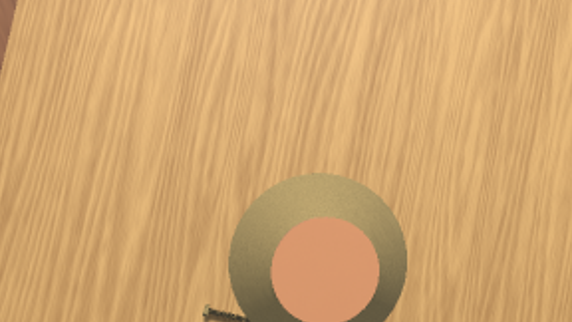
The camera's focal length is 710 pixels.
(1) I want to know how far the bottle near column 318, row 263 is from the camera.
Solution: 20 cm
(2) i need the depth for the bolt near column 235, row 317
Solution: 32 cm
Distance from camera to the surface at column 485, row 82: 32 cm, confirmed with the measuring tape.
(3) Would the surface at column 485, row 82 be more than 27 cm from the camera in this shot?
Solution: yep
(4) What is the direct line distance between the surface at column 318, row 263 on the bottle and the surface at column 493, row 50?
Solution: 18 cm
